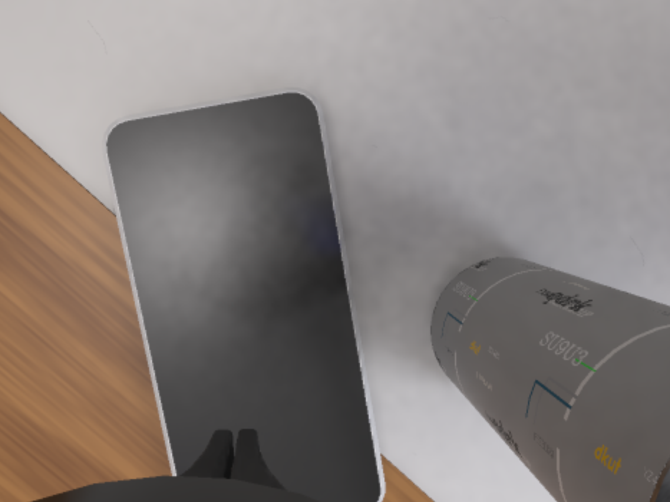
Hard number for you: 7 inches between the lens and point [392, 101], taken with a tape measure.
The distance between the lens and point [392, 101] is 7 inches.
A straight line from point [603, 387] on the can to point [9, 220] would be 6 inches long.
